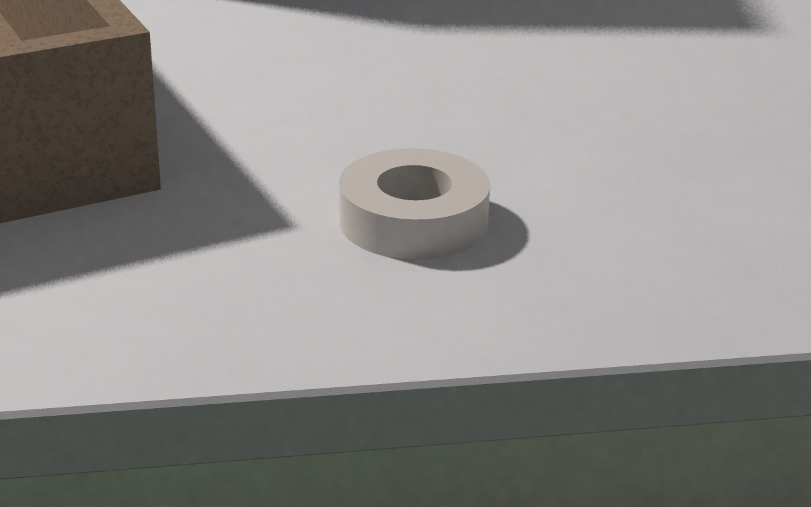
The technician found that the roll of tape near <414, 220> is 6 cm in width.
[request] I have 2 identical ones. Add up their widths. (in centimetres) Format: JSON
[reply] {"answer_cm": 12}
